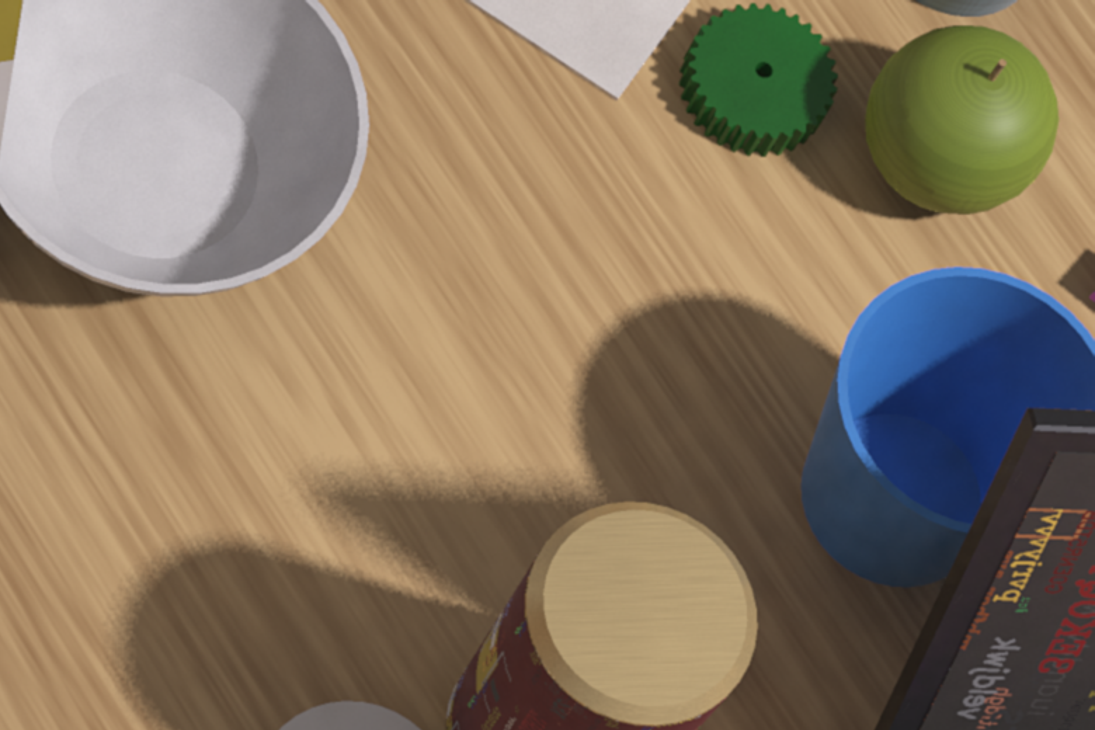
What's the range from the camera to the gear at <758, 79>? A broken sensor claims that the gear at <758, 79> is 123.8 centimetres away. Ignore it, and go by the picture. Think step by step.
Real size ~ 5.0 cm
Opposite edges: (694, 40), (821, 119)
Size in the image = sqrt((821 - 694)**2 + (119 - 40)**2) = 150 px
Focal length ~ 3330 px
Distance = focal length * real size / size in the image = 3330 * 5.0 / 150 = 111.0 cm
